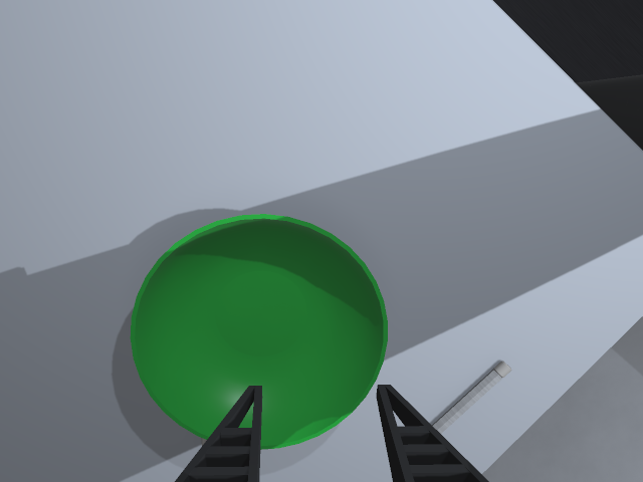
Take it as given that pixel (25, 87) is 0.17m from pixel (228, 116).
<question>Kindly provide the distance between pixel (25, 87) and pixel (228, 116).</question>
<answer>0.17m.</answer>
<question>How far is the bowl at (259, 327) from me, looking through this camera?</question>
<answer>0.445m.</answer>
